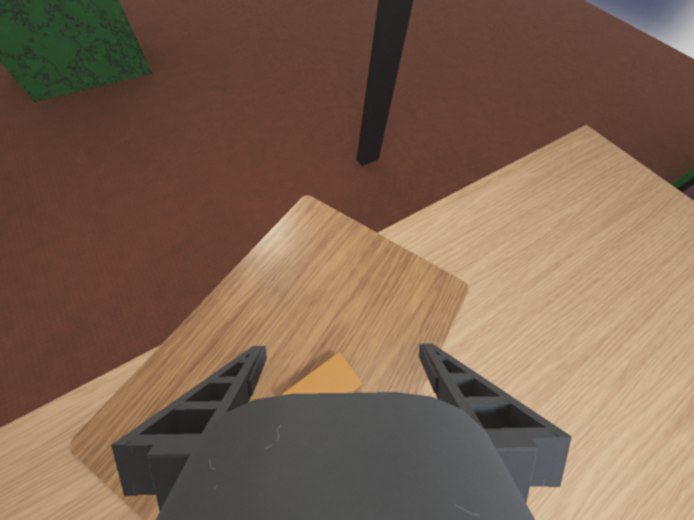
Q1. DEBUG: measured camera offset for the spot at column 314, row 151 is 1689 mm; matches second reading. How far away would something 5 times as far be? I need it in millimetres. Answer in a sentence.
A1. That comes to 8445 mm.

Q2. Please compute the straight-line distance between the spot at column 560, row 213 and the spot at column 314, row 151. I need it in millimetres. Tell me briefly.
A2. Straight line: 1368 mm.

